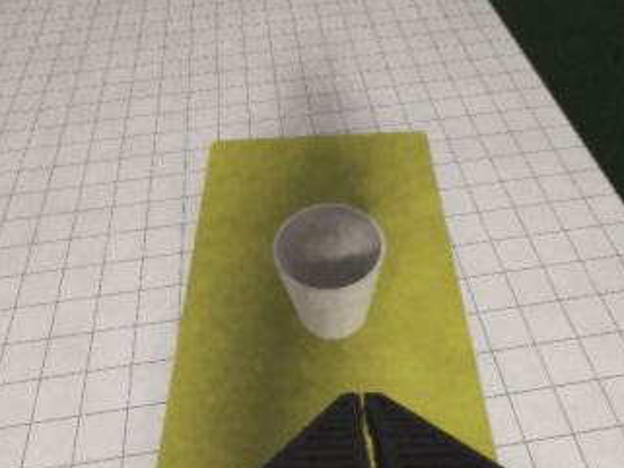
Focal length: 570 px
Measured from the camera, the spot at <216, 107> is 68.2 centimetres away.
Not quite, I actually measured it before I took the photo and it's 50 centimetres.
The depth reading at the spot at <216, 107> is 50 centimetres.
